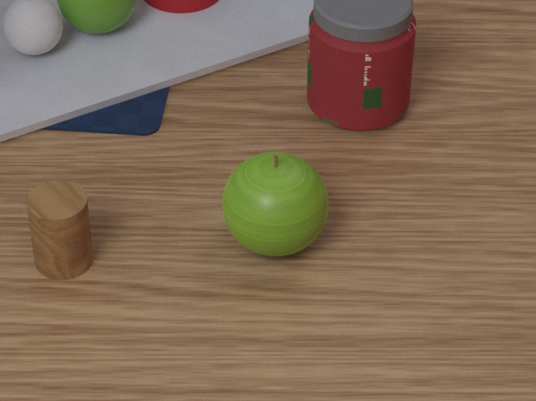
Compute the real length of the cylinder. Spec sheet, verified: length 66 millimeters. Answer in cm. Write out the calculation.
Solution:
True span = 6.6 cm (from the question)
Answer: 6.6 cm
